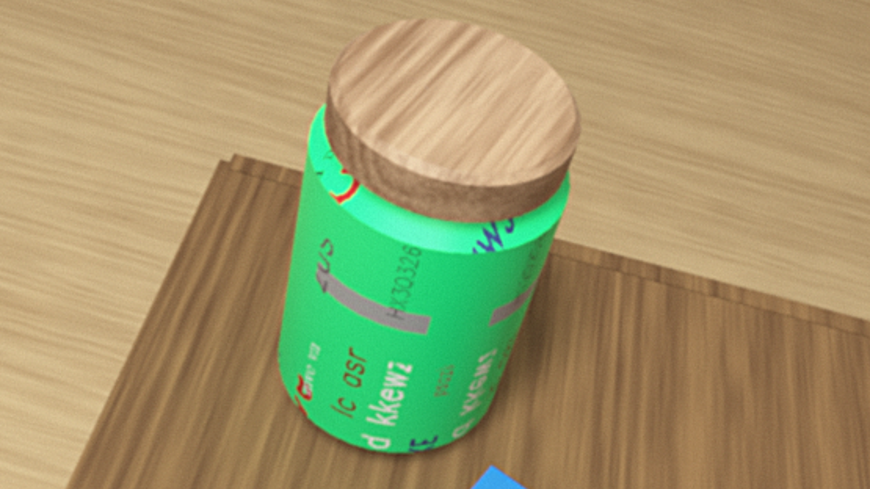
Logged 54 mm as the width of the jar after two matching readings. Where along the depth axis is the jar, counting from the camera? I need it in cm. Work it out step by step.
Real size ≈ 5.4 cm, as given
Endpoints: (298, 213), (544, 259)
Apparent size = √((544 − 298)² + (259 − 213)²) = 250 px
Focal length ≈ 1130 px
Distance = focal length × real size / apparent size = 1130 × 5.4 / 250 = 24.4 cm
